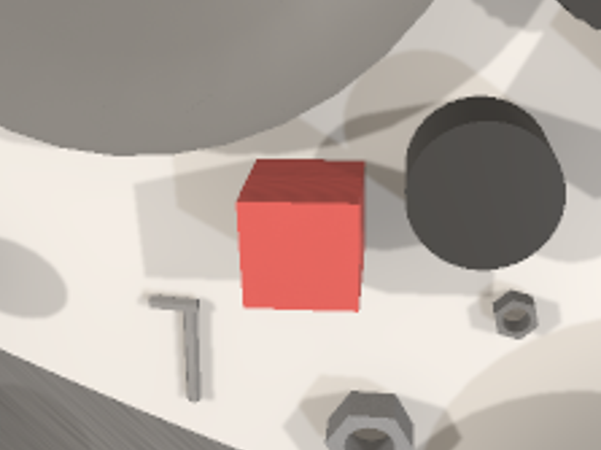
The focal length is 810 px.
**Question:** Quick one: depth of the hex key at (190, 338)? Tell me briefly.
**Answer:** The depth is 26 centimeters.

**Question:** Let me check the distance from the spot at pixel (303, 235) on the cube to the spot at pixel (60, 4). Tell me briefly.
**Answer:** About 9 centimeters.

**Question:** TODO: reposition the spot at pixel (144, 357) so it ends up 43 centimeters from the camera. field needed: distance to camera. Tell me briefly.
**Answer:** 27 centimeters or so.

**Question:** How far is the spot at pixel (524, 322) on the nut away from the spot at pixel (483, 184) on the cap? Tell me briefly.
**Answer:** I get 6 centimeters.

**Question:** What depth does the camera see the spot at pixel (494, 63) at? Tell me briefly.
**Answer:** I'd estimate 22 centimeters.

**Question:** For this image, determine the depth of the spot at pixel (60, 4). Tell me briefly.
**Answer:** Depth: 22 centimeters.

